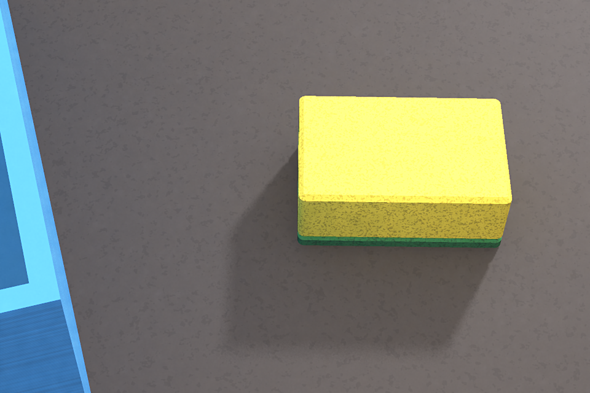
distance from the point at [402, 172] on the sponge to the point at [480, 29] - 13.4 centimetres
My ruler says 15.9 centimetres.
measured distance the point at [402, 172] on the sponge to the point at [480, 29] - 15.9 centimetres
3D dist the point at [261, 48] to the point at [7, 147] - 32.3 centimetres
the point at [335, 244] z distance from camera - 64.5 centimetres
